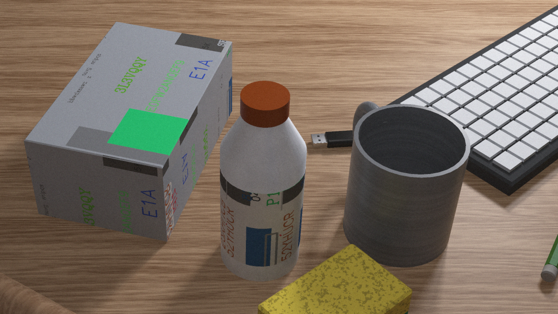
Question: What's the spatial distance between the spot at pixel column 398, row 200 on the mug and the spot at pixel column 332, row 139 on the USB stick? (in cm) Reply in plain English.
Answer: 14.2 cm or so.

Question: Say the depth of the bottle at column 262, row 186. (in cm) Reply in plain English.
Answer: Depth: 52 cm.

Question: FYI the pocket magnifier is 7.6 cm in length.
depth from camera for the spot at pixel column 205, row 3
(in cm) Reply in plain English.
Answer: Approximately 85.3 cm.

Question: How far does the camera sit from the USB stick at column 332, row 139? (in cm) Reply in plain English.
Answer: Approximately 68.3 cm.

